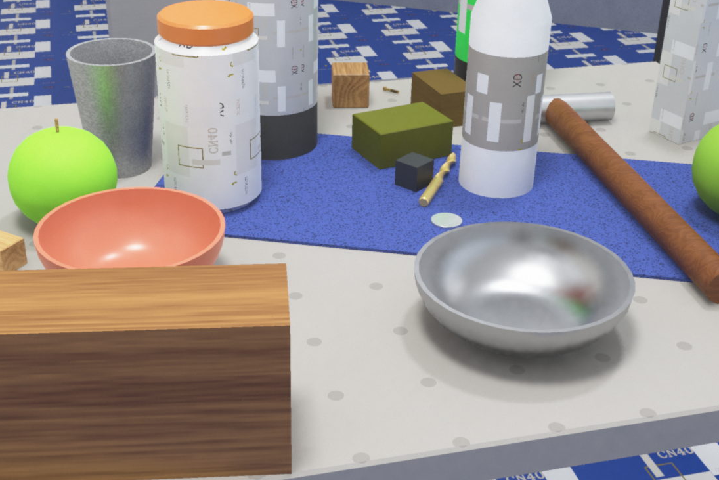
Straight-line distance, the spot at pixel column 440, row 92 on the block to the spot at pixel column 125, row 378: 52cm.
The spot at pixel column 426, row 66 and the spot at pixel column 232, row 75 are 276cm apart.
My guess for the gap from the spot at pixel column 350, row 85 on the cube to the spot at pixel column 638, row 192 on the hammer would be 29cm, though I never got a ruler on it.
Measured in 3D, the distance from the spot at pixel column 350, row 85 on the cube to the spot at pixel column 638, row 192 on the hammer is 31cm.
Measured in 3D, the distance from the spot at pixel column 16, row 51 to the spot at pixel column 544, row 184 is 301cm.
